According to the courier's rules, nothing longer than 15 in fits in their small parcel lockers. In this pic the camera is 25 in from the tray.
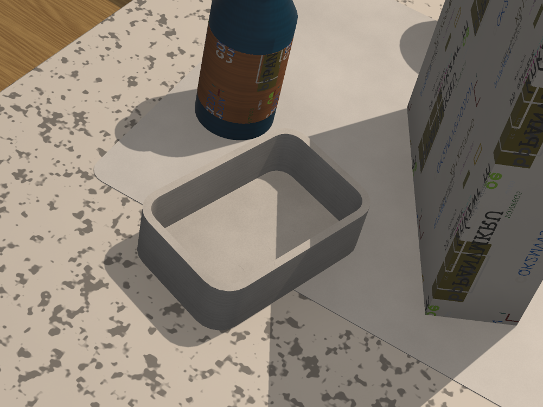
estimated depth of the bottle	25 in.
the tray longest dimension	5 in.
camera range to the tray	25 in.
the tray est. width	3 in.
